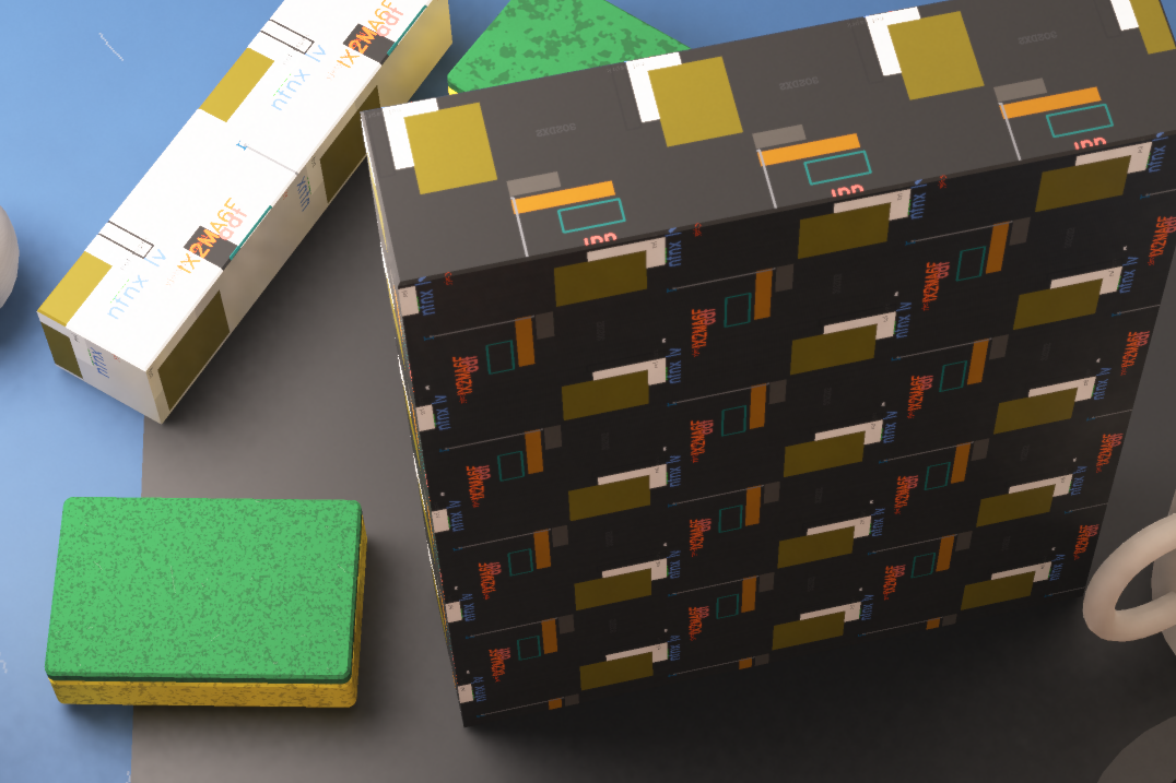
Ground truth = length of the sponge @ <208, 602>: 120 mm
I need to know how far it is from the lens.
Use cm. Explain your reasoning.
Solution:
True span = 12.0 cm, as given
Edge pixels: (52, 600), (361, 603)
Apparent span = √((361 - 52)² + (603 - 600)²) = 309 px
Focal length ≈ 3270 px
Distance = focal length × true span / apparent span = 3270 × 12.0 / 309 = 127.0 cm
